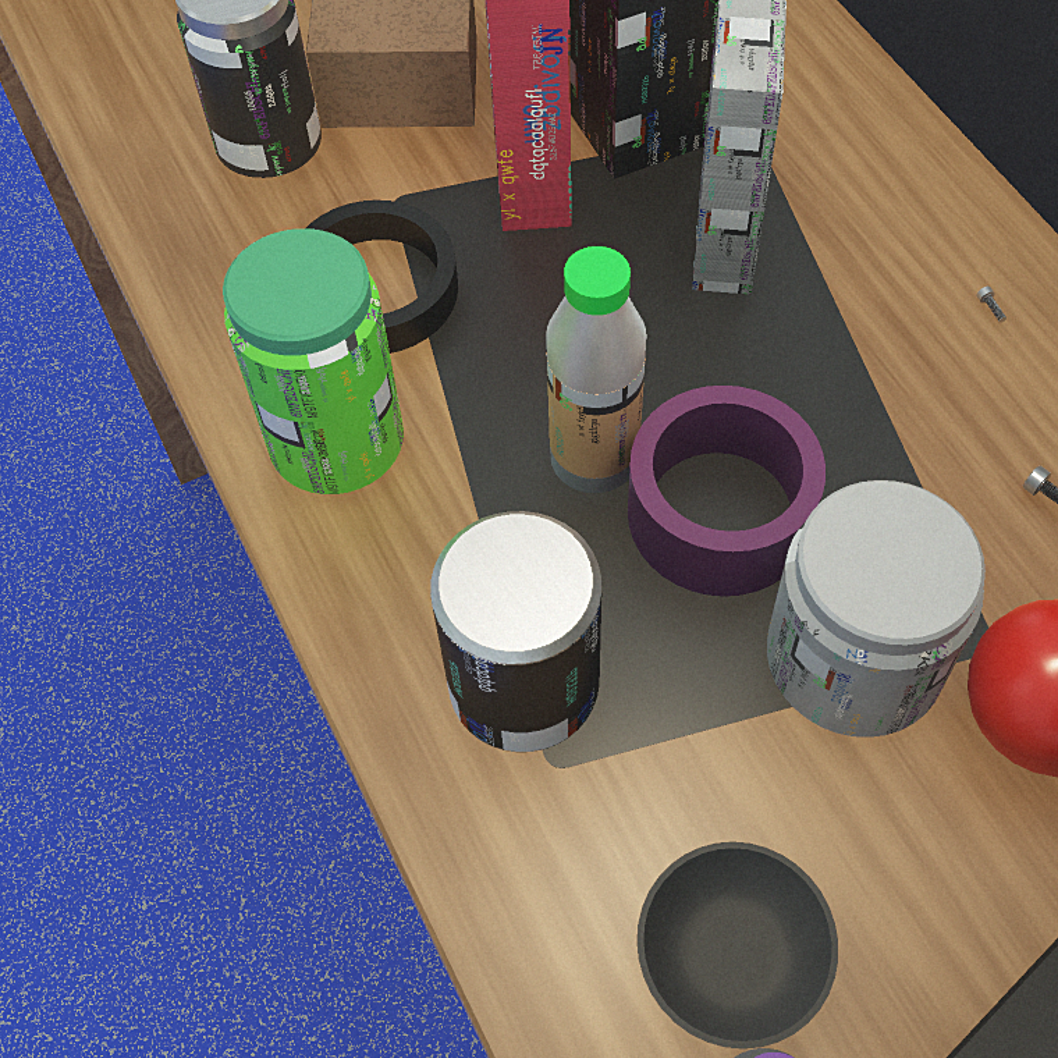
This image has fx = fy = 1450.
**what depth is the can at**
around 610 mm

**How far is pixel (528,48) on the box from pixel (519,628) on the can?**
around 319 mm

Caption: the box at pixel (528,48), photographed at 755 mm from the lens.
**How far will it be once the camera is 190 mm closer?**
565 mm

